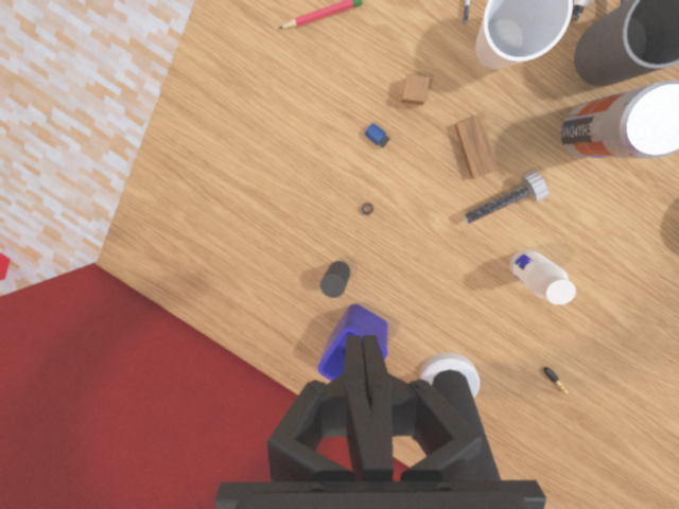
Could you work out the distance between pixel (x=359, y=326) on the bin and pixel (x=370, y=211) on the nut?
Around 16.5 centimetres, point to point.
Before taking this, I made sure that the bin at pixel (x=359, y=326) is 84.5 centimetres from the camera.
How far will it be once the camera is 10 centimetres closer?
Going by the figure you gave, it's 74.5 centimetres.
